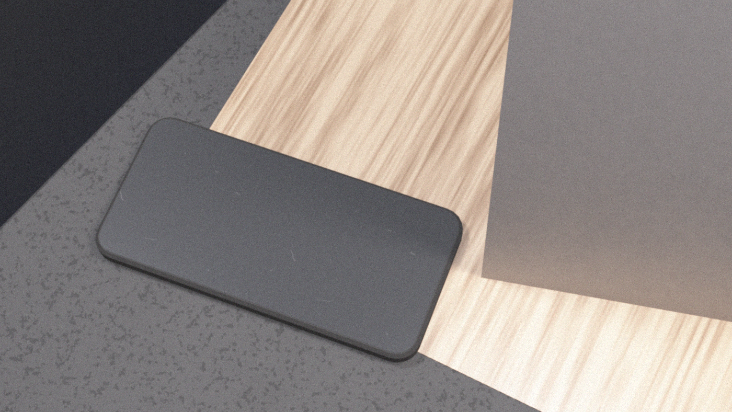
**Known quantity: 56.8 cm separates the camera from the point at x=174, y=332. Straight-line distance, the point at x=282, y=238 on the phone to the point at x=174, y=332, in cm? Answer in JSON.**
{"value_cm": 6}

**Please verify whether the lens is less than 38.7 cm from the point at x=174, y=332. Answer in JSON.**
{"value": false}

